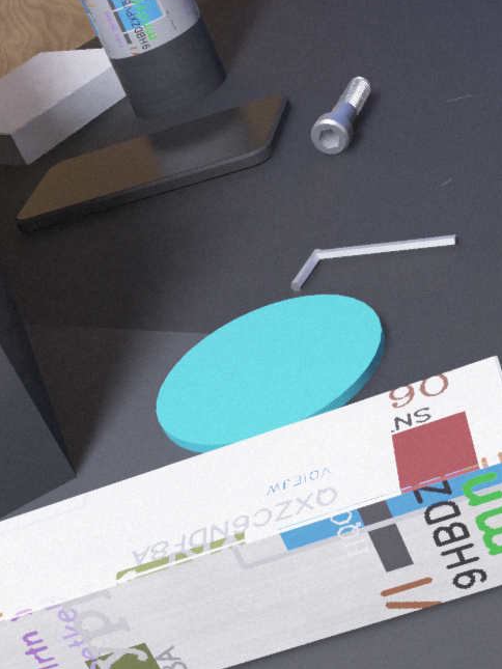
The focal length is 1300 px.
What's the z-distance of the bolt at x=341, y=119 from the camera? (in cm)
I'd estimate 59.5 centimeters.
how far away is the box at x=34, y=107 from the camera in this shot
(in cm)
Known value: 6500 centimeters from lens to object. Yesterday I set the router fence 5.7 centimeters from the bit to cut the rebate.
I think there's been a mix-up: it looks like 78.8 centimeters, not 6500 centimeters.
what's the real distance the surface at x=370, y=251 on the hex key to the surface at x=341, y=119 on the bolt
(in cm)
Around 11.3 centimeters.
